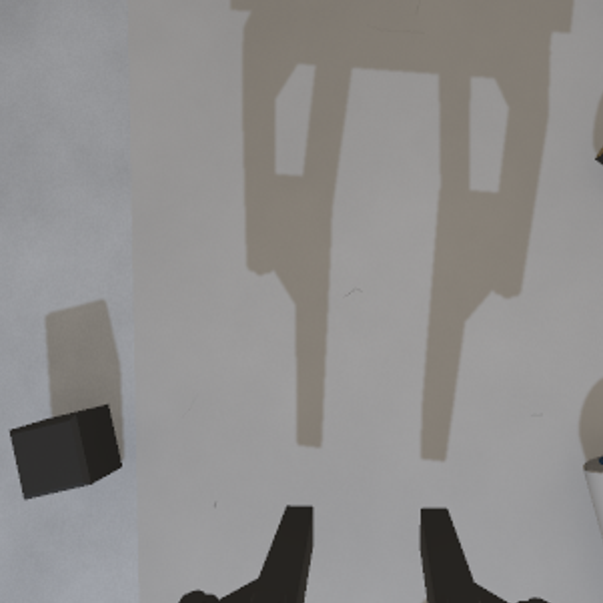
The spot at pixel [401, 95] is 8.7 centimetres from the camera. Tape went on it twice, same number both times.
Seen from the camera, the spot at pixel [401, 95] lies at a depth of 8.7 centimetres.
